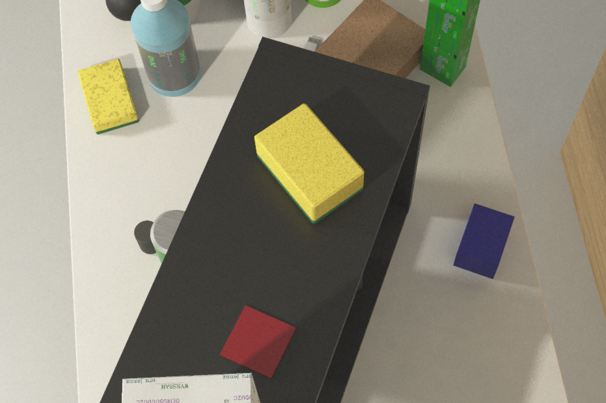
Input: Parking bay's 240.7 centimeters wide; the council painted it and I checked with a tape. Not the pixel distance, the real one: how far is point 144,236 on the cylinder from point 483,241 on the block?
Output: 39.6 centimeters
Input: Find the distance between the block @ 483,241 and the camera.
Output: 118.7 centimeters
